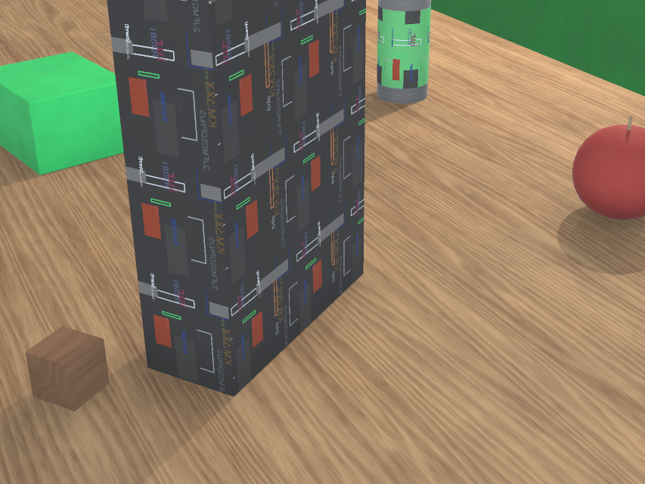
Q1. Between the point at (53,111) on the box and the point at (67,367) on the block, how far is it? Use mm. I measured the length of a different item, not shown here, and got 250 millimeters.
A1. ~338 millimeters

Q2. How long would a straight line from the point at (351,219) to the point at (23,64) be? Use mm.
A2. ~399 millimeters

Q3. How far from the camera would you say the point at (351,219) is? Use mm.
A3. ~623 millimeters

